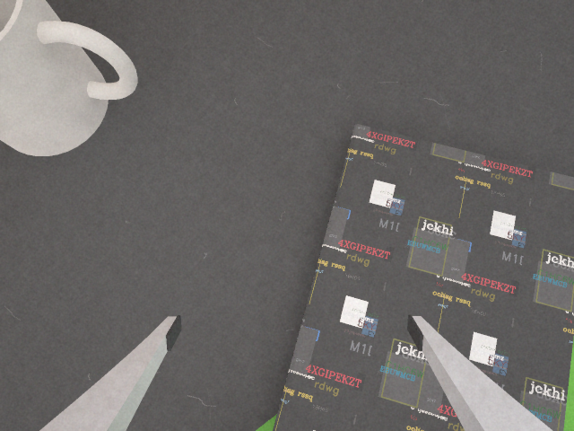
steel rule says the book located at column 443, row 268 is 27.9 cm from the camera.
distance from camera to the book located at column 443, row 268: 27.9 cm
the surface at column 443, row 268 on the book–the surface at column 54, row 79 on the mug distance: 28.1 cm
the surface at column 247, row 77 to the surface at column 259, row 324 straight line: 19.3 cm
